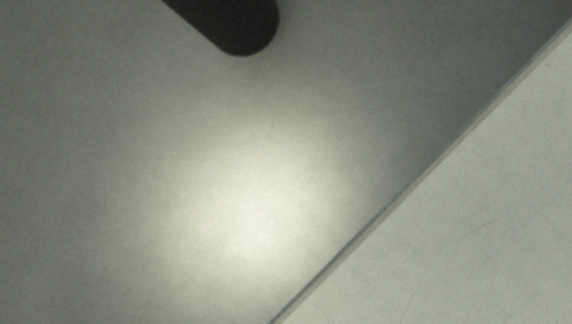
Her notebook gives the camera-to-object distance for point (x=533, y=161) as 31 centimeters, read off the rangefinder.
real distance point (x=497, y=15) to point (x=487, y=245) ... 77 centimeters
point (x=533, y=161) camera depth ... 31 centimeters
